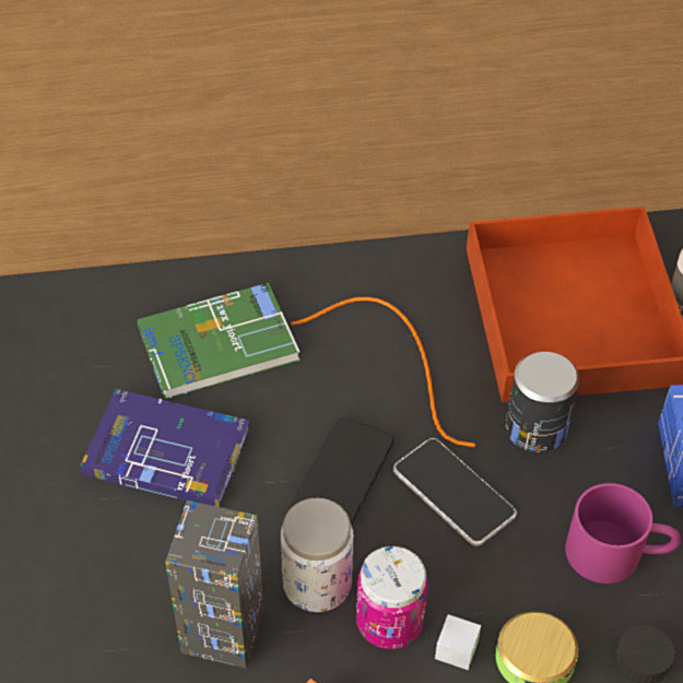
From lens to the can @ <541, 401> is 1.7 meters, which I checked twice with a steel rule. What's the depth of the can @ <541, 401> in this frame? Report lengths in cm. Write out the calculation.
Distance ≈ 170.0 cm, as given
No estimate is needed, so the answer is 170.0 cm.
